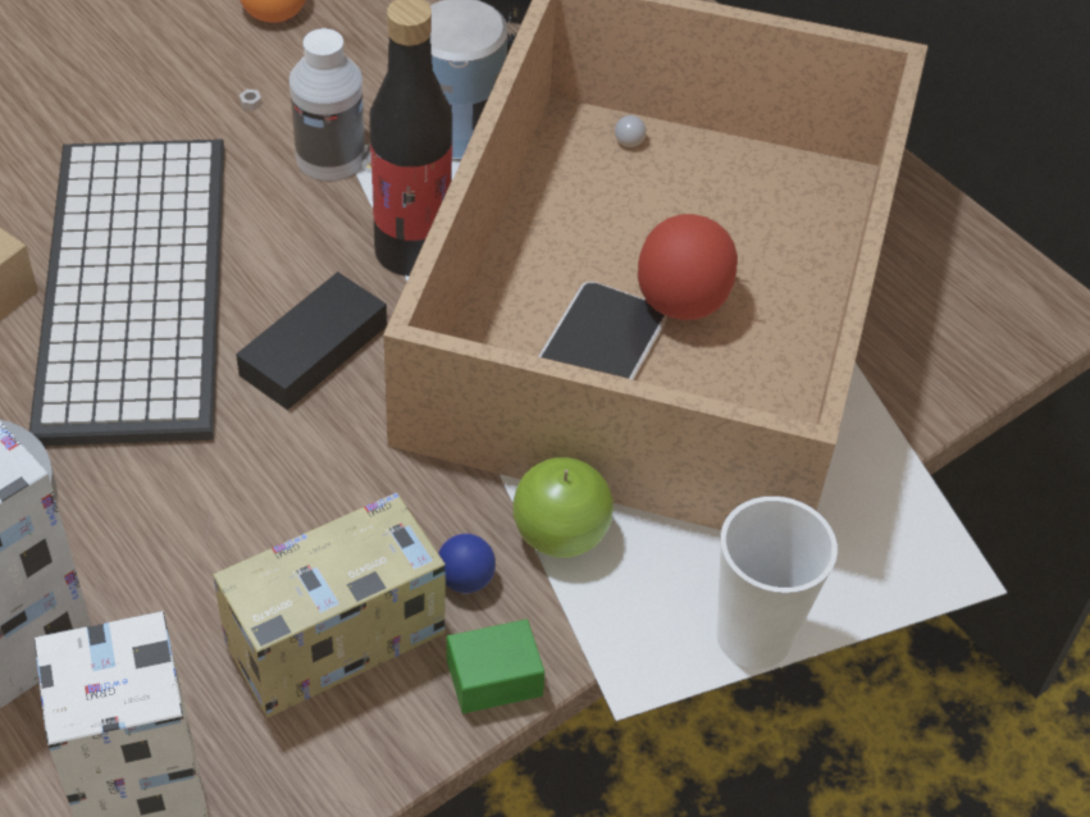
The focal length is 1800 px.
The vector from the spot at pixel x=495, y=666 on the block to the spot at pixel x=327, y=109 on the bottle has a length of 0.485 metres.
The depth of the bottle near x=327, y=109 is 1.385 metres.
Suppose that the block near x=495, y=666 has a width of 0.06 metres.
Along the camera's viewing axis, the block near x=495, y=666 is 1.175 metres out.
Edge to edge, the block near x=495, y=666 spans 0.06 metres.
